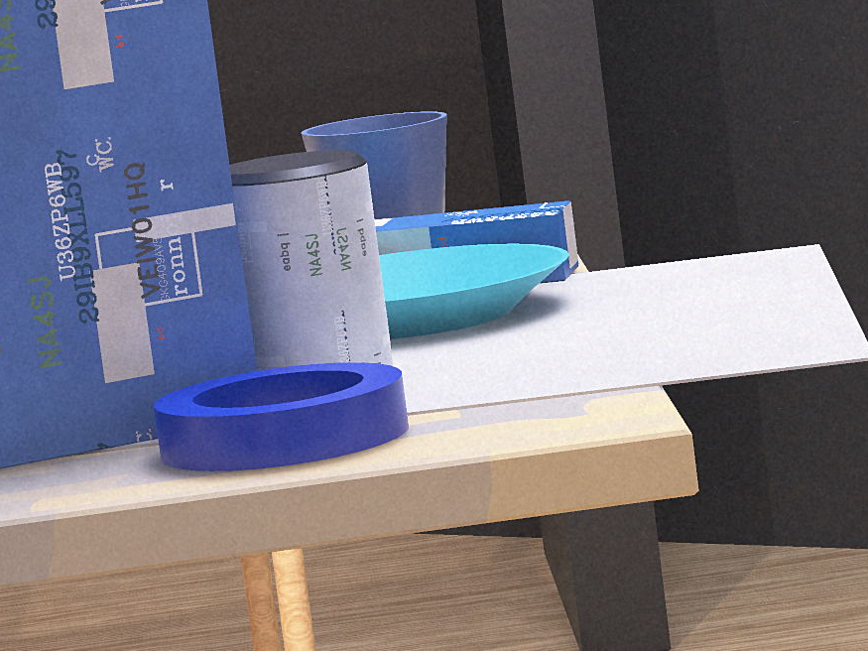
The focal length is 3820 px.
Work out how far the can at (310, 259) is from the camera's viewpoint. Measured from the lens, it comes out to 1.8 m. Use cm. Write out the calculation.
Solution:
Depth: about 180.0 cm (your figure)
Answer: 180.0 cm
